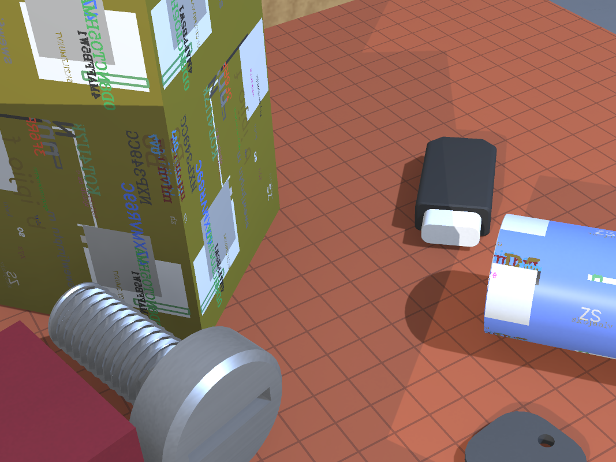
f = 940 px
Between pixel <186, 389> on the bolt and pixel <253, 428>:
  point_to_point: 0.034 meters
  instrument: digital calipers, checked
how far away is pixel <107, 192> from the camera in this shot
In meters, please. 0.288 meters
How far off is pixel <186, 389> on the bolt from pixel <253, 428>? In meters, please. 0.034 meters
